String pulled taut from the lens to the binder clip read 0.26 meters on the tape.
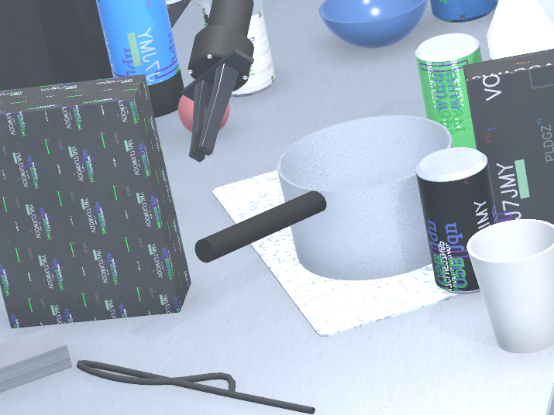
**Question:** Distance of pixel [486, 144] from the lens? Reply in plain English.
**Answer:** Roughly 2.3 meters from the viewpoint.

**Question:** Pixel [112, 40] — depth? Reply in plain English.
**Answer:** Somewhere near 2.79 meters.

